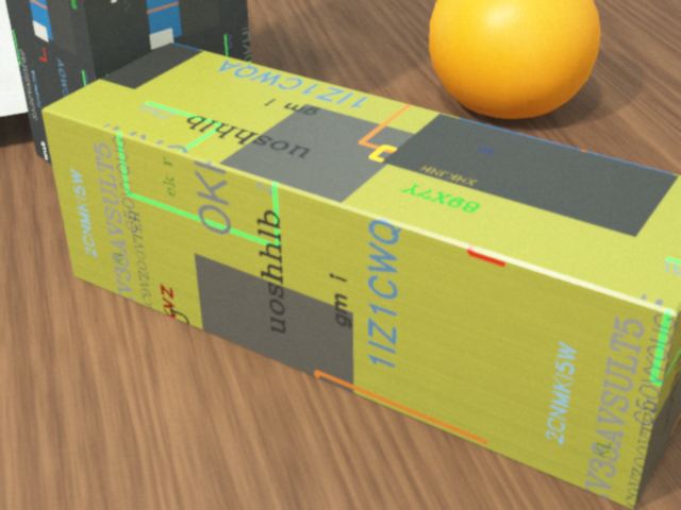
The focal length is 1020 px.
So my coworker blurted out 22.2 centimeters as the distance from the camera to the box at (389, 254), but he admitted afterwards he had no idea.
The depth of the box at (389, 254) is 28.2 centimeters.
